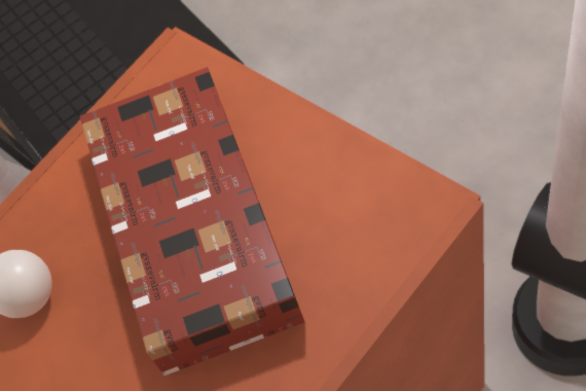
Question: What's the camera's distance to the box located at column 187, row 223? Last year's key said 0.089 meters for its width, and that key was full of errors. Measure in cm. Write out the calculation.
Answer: Real size ≈ 9.0 cm
Edge pixels: (118, 247), (256, 194)
Size in the image = sqrt((256 - 118)^2 + (247 - 194)^2) = 148 px
Focal length ≈ 1020 px
Depth = focal length * real size / size in the image = 1020 * 9.0 / 148 = 62.0 cm
